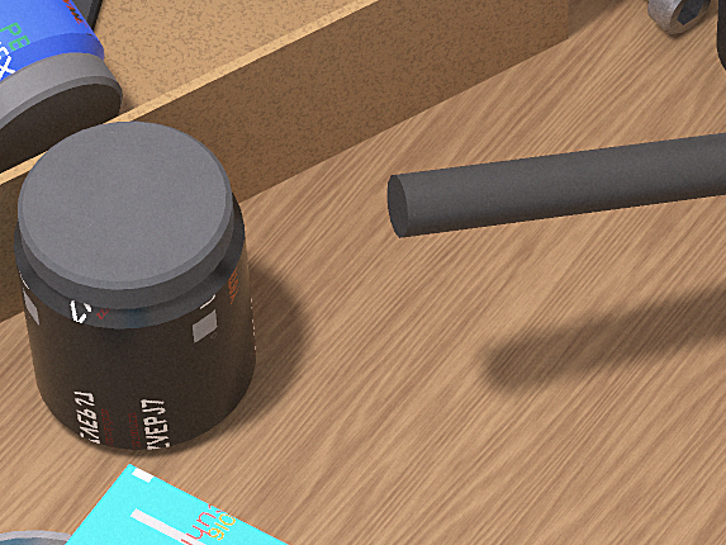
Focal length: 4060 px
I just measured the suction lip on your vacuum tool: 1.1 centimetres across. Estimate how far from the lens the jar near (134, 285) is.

138 centimetres

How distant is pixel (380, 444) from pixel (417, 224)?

11.8 centimetres

